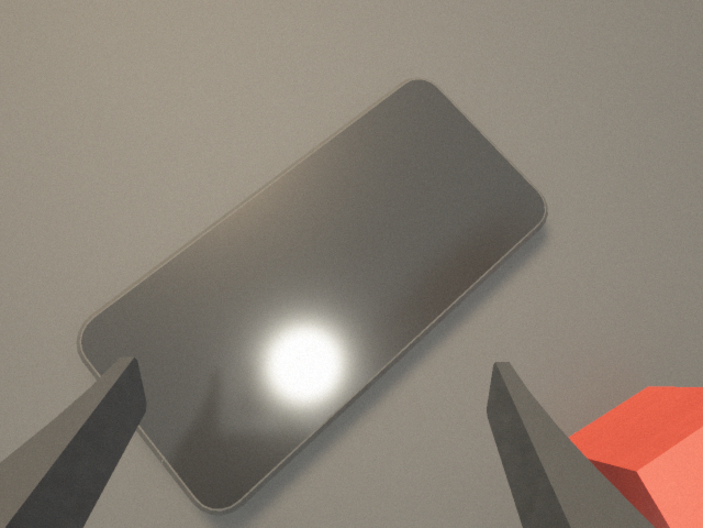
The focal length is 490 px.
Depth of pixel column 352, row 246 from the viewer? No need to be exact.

approximately 16 cm

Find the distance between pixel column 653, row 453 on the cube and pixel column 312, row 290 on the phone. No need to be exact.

approximately 10 cm

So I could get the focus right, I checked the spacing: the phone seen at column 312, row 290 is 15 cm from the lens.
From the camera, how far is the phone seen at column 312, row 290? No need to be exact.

15 cm

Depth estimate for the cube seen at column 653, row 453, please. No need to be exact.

approximately 12 cm

